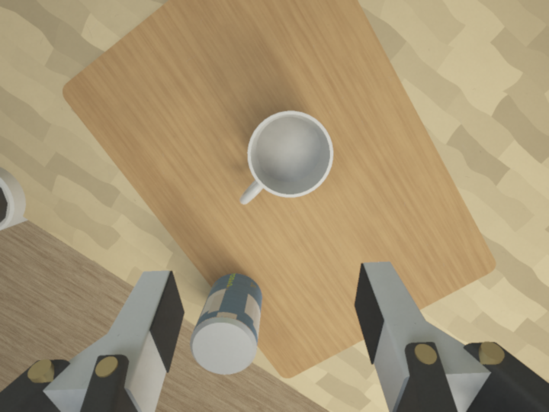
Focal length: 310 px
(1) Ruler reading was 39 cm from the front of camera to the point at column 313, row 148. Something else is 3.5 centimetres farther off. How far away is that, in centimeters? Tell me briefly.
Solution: It works out to 42.5 centimetres.
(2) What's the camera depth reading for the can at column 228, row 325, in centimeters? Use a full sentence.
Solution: Relative to the camera, the can at column 228, row 325 sits at a depth of 33.3 centimetres.
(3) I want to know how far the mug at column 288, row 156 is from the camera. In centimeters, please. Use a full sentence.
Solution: The depth of the mug at column 288, row 156 is 39.3 centimetres.
